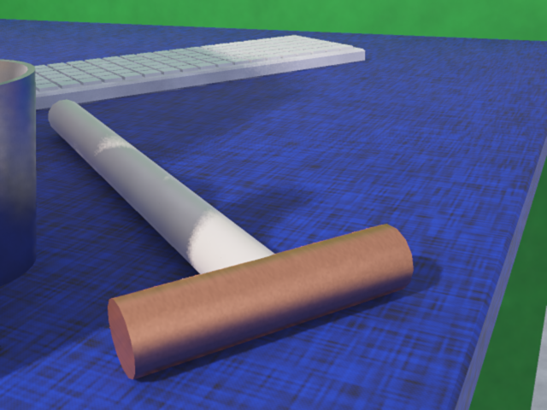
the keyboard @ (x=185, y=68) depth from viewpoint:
62.7 cm.
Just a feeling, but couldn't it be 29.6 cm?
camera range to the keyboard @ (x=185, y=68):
62.7 cm.
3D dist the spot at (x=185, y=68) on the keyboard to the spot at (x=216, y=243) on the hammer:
40.2 cm.
